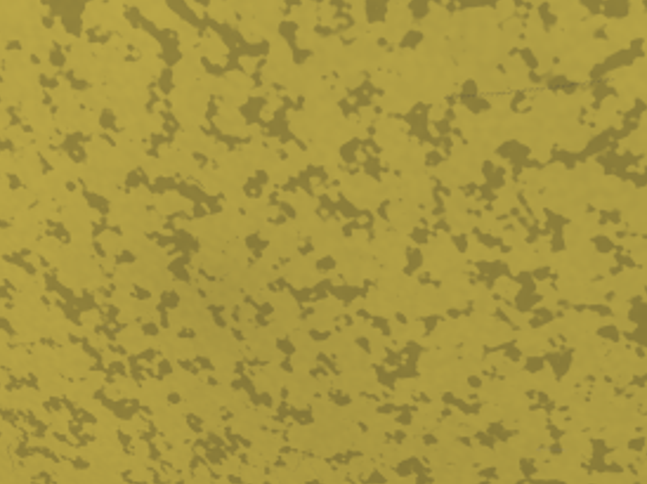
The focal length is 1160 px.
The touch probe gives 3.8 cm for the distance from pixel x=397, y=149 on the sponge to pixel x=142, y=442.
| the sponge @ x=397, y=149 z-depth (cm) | 7.6 |
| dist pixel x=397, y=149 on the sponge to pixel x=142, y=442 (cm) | 3.8 |
